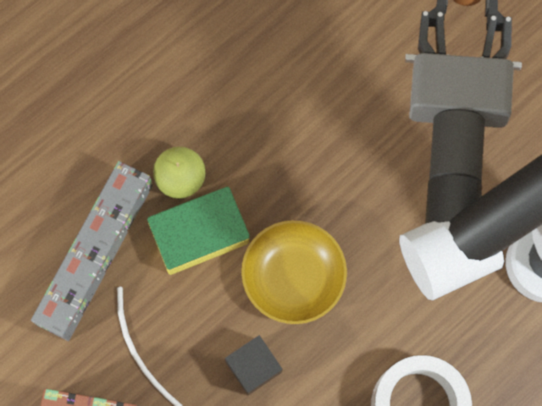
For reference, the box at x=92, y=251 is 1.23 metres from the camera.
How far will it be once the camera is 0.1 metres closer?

That comes to 1.13 metres.

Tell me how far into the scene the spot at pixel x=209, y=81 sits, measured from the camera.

1.33 metres from the camera.

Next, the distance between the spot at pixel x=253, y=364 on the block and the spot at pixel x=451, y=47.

0.45 metres

